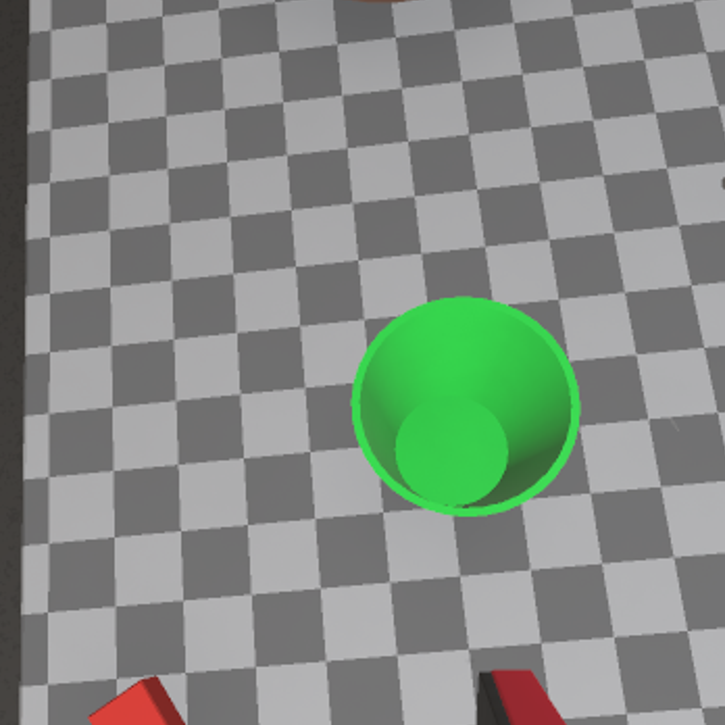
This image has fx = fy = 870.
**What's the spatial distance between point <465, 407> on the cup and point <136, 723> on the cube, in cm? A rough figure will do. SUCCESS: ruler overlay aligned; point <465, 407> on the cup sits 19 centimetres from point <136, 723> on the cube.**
19 centimetres

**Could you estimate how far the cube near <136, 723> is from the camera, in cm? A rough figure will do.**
34 centimetres

